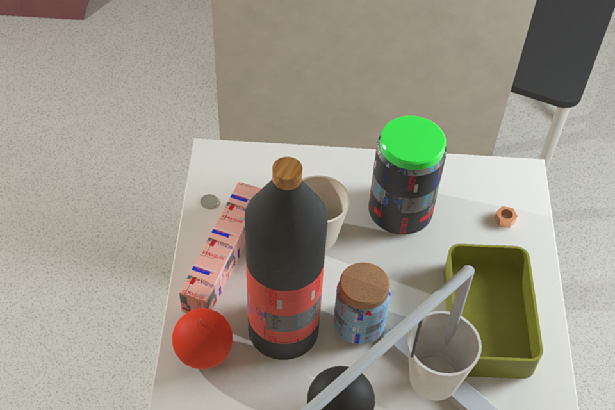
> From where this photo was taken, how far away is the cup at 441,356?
1082 millimetres
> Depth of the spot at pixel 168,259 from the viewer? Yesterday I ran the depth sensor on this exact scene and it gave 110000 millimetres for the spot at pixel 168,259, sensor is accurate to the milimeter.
Roughly 2325 millimetres. The 110000 millimetres figure must have the wrong number or unit.
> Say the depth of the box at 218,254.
1185 millimetres
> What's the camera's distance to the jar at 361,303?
1087 millimetres
